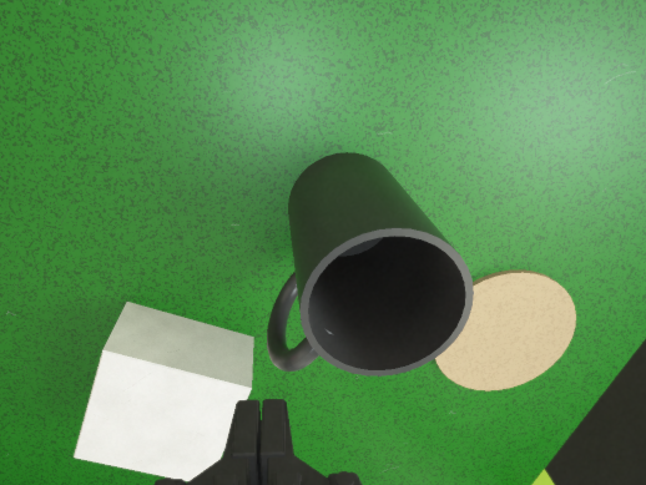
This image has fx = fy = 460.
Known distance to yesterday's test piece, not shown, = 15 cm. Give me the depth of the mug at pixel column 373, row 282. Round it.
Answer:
25 cm.
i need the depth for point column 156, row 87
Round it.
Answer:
23 cm.
